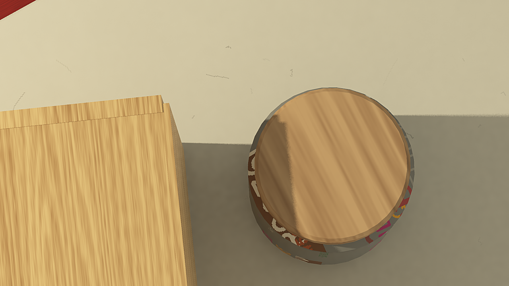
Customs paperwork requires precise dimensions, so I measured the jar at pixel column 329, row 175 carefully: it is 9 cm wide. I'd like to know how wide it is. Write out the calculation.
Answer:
Physical size = 9.0 cm (given)
No estimate is needed, so the answer is 9.0 cm.
